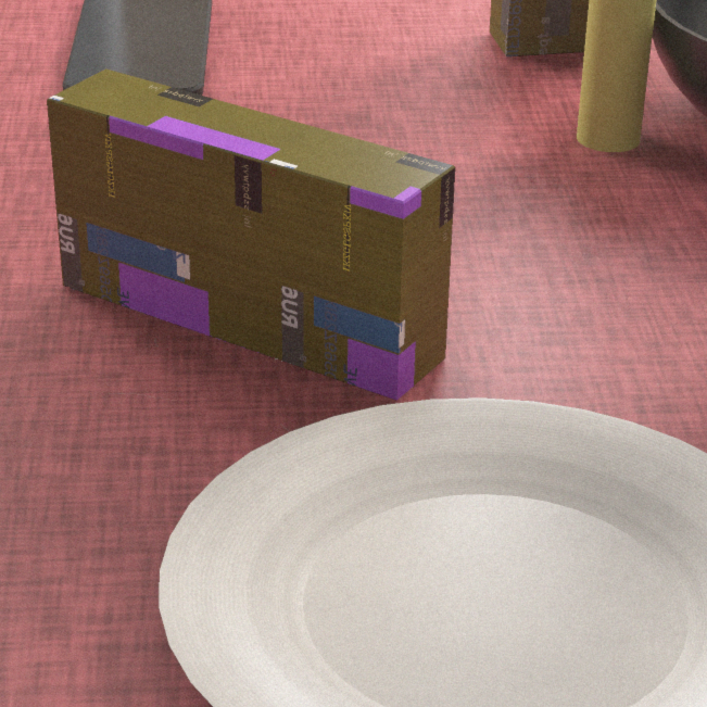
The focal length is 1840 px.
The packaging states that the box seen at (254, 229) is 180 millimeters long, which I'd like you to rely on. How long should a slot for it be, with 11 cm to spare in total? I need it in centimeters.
That comes to 29 cm.

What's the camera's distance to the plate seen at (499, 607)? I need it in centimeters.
The camera is 63.7 cm from the plate seen at (499, 607).

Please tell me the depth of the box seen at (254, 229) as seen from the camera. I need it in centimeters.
That's 74.6 cm.

